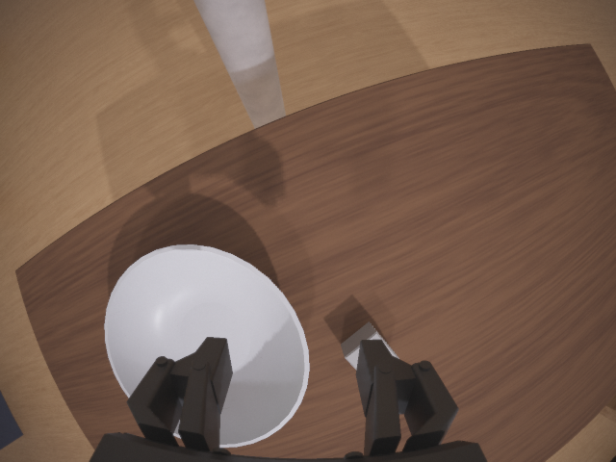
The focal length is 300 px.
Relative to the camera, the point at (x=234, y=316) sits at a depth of 218 mm.
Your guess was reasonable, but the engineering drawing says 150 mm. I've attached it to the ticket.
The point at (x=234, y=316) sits 150 mm from the camera.
